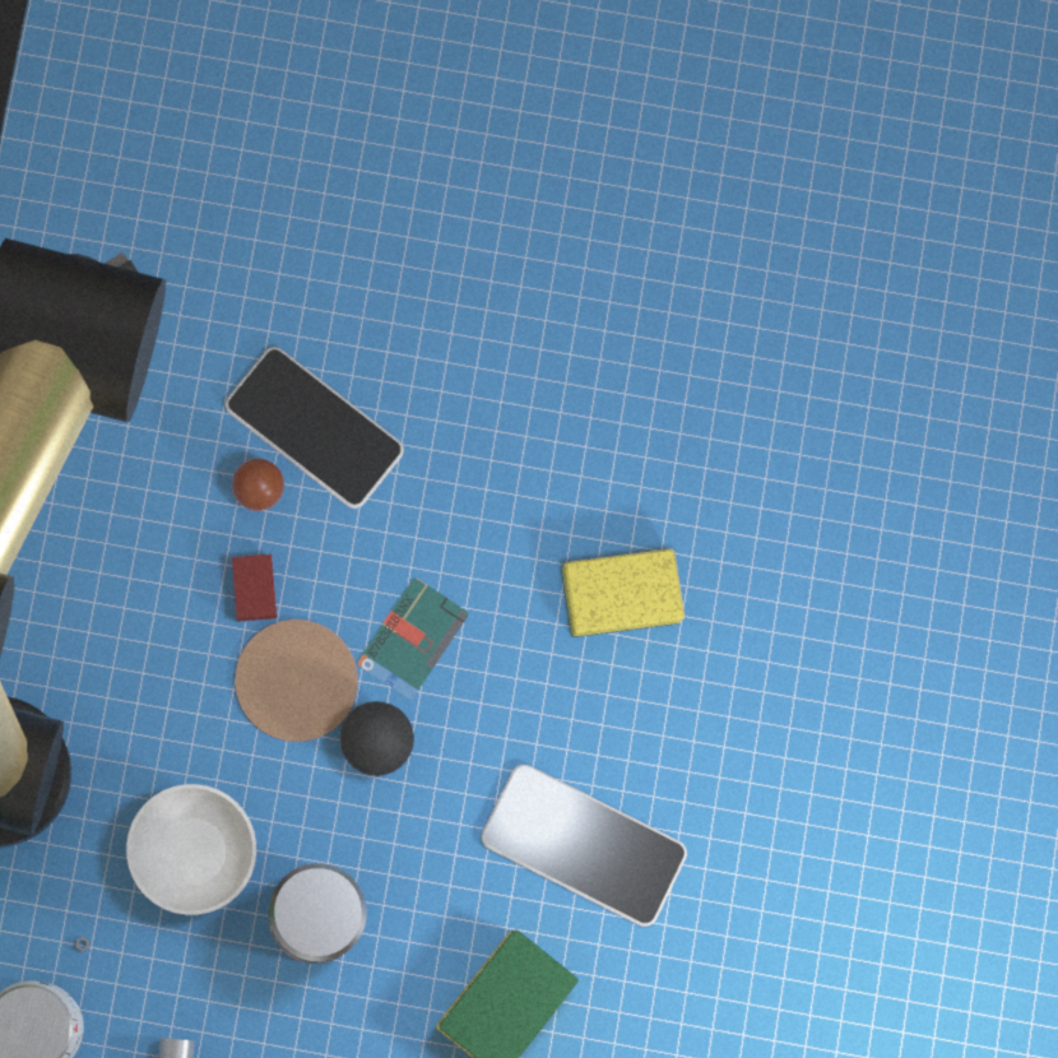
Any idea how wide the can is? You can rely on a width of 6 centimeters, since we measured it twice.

6 centimeters wide.

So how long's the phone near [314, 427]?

It's 11 centimeters long.

